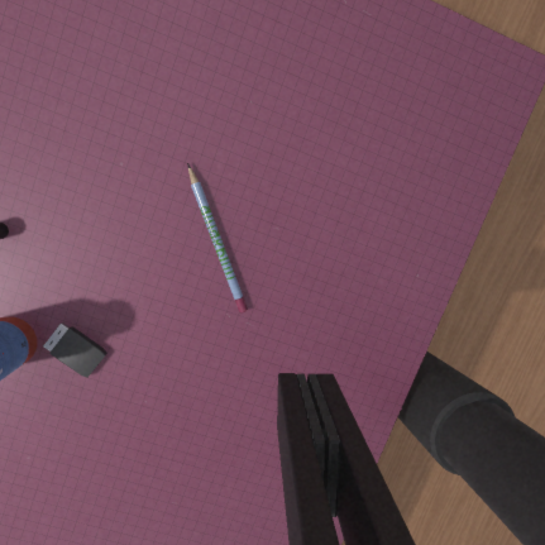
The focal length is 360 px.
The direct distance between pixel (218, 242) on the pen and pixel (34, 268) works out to 0.164 metres.
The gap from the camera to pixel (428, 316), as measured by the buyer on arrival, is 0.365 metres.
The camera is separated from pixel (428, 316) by 0.365 metres.
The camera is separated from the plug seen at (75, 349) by 0.315 metres.
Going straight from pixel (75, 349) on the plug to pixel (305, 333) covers 0.212 metres.
